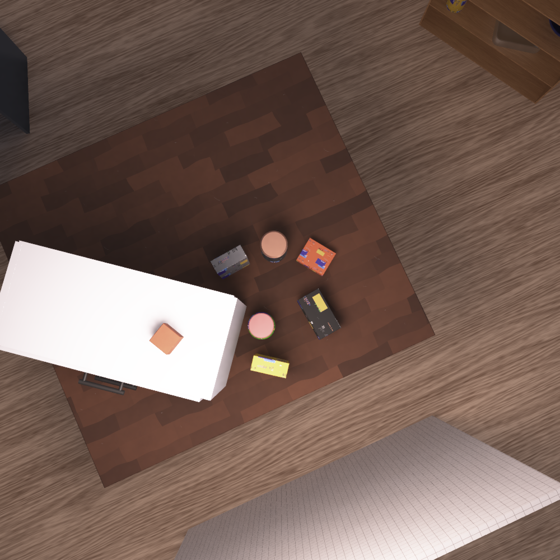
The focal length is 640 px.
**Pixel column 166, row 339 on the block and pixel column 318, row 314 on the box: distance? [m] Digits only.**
0.51

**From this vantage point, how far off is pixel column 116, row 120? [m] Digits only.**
2.57

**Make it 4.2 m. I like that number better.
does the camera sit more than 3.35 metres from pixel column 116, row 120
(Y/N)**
N

